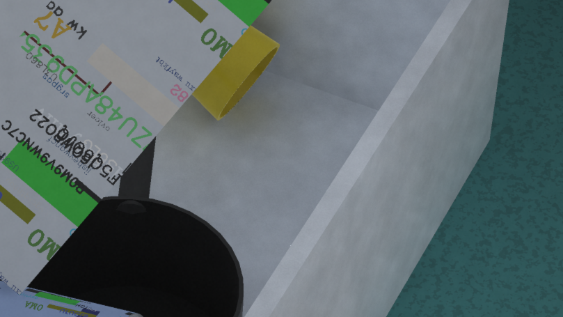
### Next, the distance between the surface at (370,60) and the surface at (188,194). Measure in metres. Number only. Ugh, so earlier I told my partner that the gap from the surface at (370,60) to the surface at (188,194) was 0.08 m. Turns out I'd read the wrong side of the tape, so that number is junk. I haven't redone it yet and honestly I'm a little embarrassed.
0.18

